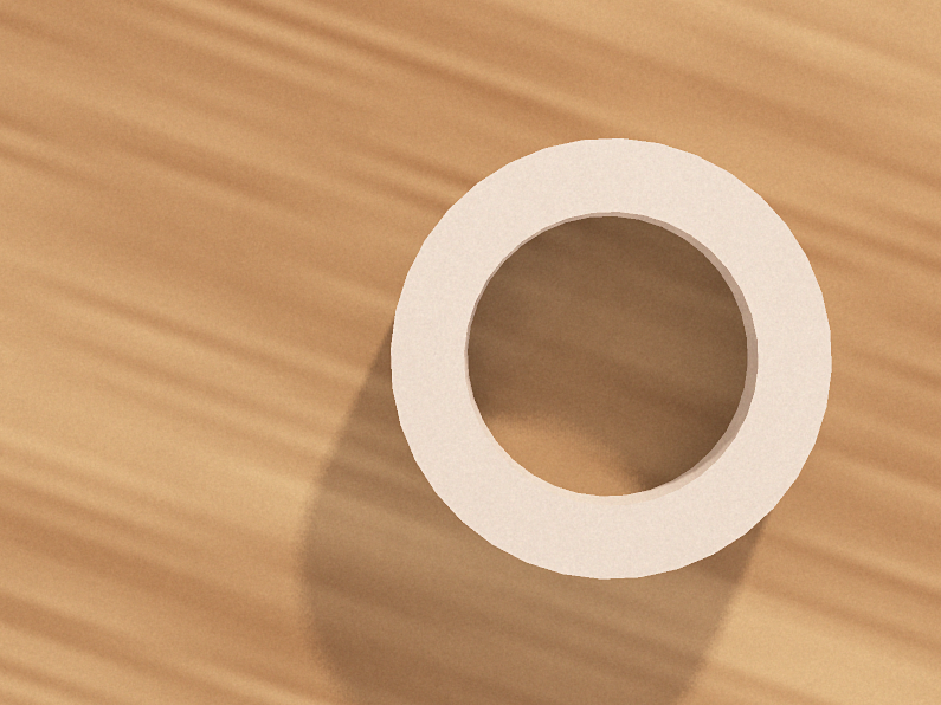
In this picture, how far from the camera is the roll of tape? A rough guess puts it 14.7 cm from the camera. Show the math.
True size ≈ 4.8 cm
Opposite edges: (396, 406), (825, 311)
Size in pixels = sqrt((825 - 396)^2 + (406 - 311)^2) = 439 px
Focal length ≈ 3470 px
Depth = focal length * true size / size in pixels = 3470 * 4.8 / 439 = 37.9 cm
